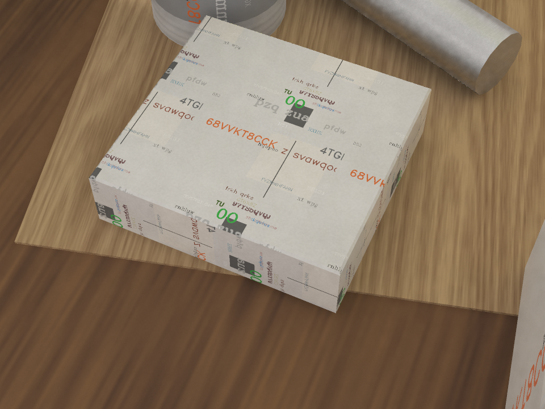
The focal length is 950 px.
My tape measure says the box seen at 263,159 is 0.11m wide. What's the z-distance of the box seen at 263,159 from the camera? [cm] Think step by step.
Actual span = 11.0 cm (given)
Edge pixels: (142, 104), (388, 203)
Apparent span = √((388 − 142)² + (203 − 104)²) = 265 px
Distance = focal length × actual span / apparent span = 950 × 11.0 / 265 = 39.4 cm
